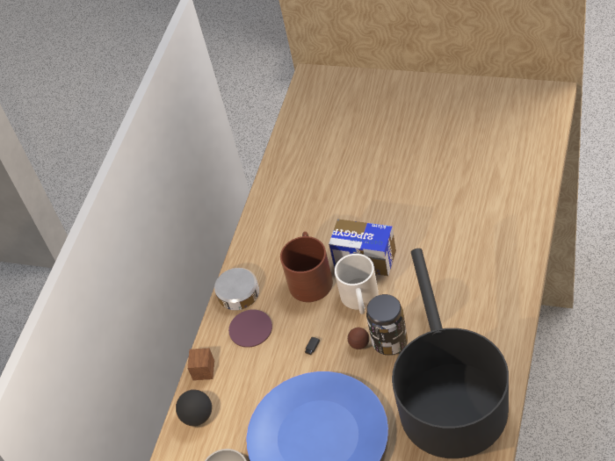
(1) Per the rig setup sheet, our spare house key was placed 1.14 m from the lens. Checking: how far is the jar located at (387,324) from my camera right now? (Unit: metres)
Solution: 2.07
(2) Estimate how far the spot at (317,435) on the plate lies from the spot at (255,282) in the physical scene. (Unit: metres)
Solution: 0.35
